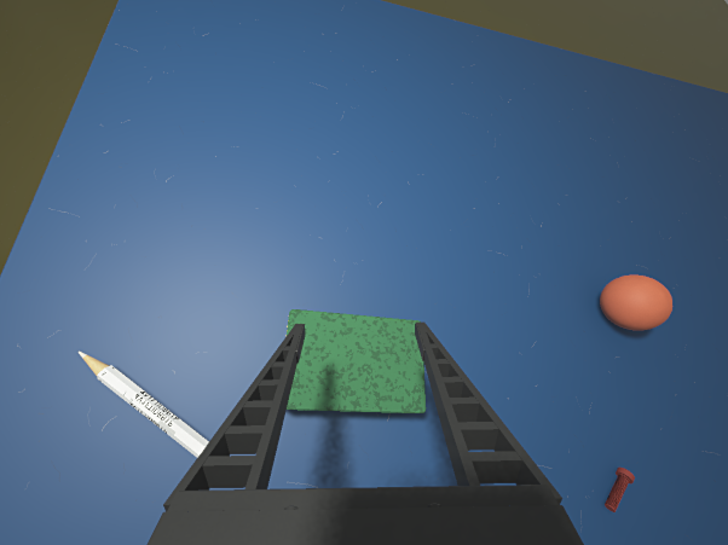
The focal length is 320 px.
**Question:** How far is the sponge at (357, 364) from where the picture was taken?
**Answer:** 0.24m

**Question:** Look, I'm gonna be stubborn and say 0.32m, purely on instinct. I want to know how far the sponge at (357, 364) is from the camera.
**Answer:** 0.24m

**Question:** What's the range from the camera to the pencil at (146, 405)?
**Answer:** 0.22m

